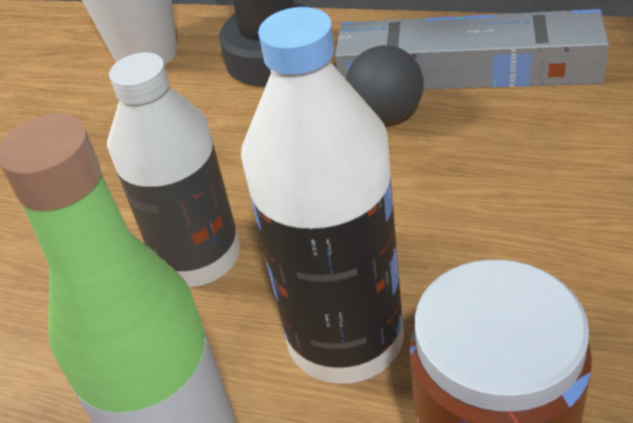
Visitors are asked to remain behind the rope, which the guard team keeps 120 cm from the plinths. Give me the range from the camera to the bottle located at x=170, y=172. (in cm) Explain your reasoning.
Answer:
Real size ≈ 5.6 cm
Edge pixels: (122, 184), (215, 153)
Size in the image = sqrt((215 - 122)^2 + (184 - 153)^2) = 98 px
Focal length ≈ 820 px
Depth = focal length * real size / size in the image = 820 * 5.6 / 98 = 46.9 cm
